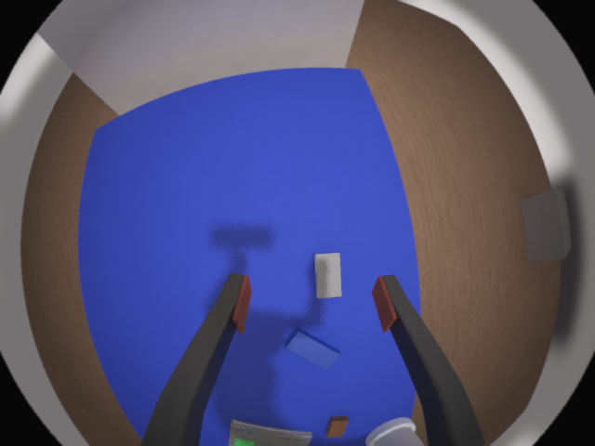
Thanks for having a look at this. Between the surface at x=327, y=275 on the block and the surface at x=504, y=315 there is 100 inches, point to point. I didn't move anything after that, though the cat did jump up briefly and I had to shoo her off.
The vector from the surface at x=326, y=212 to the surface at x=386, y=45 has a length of 105.9 inches.
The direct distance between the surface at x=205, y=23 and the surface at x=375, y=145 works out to 15.7 inches.
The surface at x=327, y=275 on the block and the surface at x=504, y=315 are 100 inches apart.
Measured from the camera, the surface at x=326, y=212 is 10.3 inches away.
